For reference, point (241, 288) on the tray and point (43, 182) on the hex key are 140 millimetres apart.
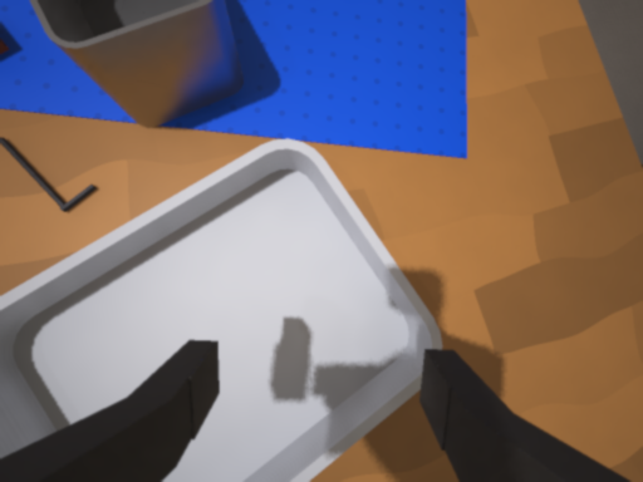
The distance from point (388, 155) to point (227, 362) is 179 millimetres.
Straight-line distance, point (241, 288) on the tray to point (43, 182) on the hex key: 140 millimetres.
